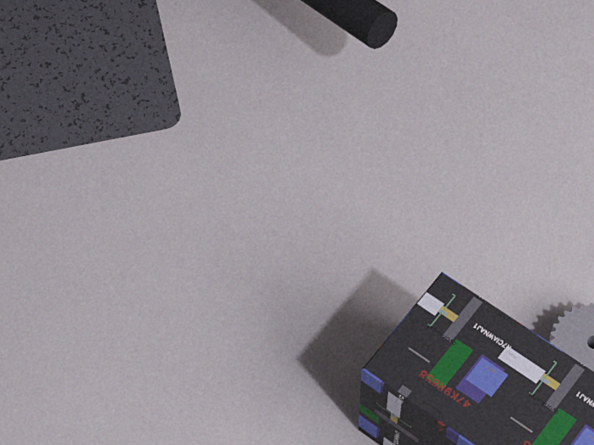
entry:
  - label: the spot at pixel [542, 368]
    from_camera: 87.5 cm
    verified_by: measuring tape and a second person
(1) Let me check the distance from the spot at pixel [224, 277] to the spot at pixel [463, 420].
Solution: Roughly 21.1 cm.
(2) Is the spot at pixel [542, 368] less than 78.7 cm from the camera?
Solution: No.
